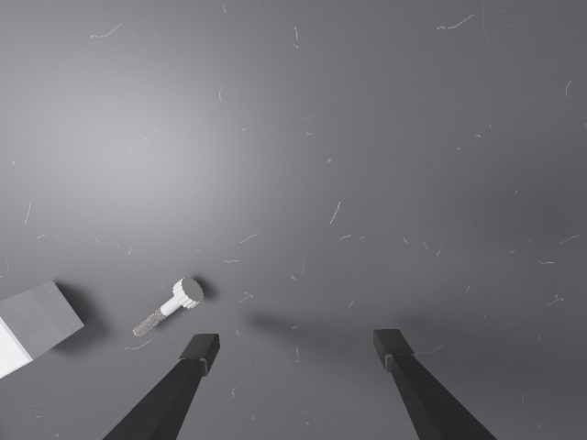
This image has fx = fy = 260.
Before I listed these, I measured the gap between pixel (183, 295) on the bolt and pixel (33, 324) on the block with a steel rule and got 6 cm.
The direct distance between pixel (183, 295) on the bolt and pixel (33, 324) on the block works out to 6 cm.
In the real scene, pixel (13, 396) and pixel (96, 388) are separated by 4 cm, point to point.
